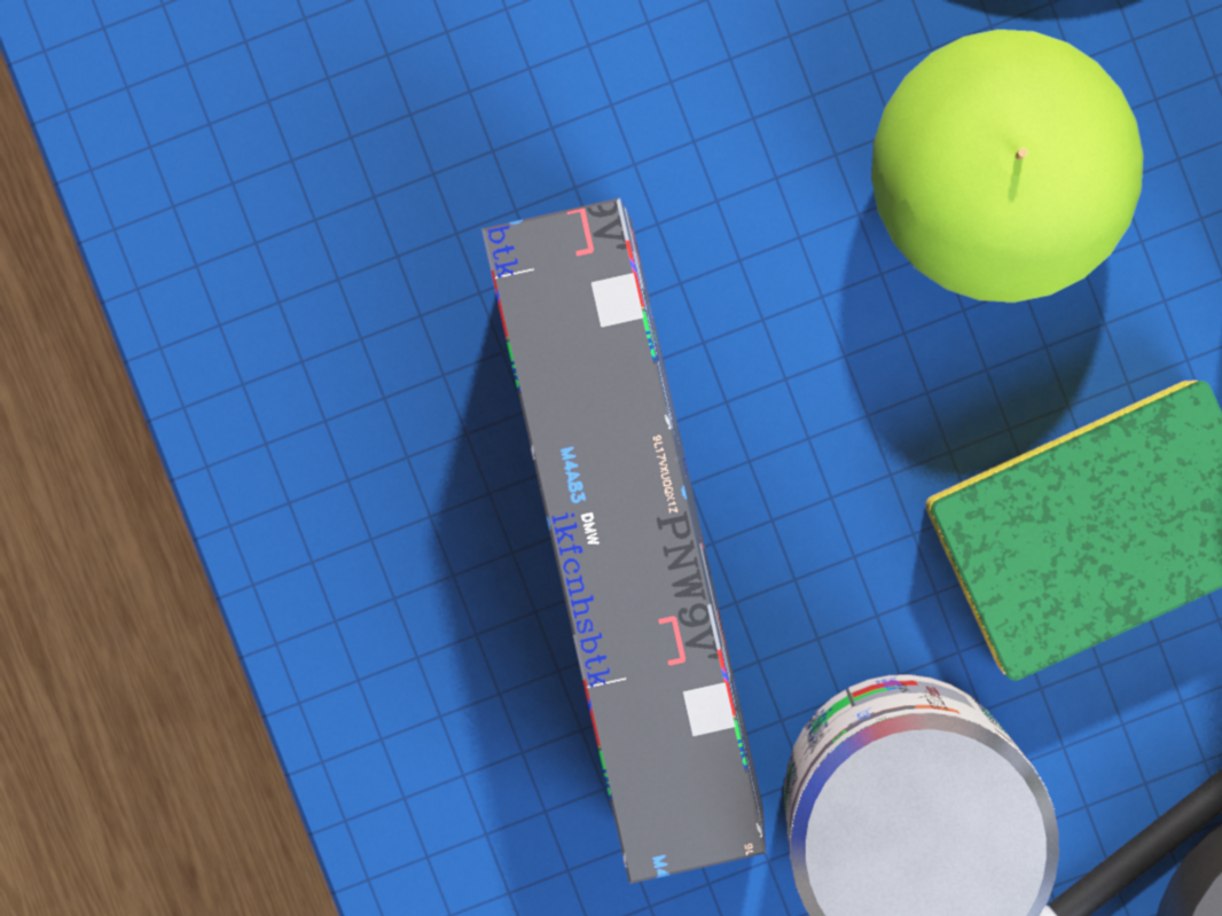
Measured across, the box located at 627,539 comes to 4.1 cm.
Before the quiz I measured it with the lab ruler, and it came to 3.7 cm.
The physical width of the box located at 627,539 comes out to 3.7 cm.
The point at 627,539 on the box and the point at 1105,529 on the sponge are 13.8 cm apart.
